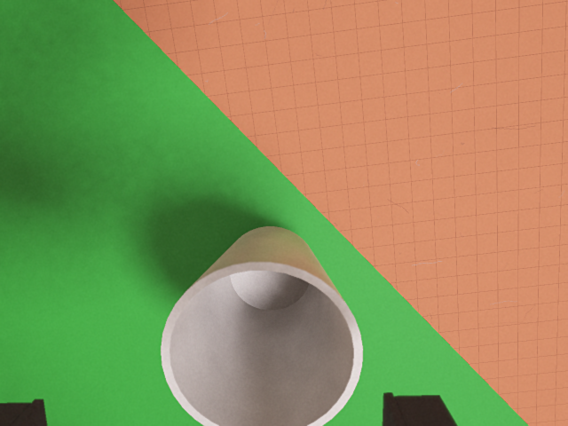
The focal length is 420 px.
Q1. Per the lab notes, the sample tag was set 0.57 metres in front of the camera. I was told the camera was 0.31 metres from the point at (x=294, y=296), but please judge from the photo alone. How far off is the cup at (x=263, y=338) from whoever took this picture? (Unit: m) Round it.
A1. 0.21

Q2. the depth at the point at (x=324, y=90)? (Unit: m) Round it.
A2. 0.21

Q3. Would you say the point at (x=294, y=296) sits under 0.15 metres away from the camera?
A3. No.

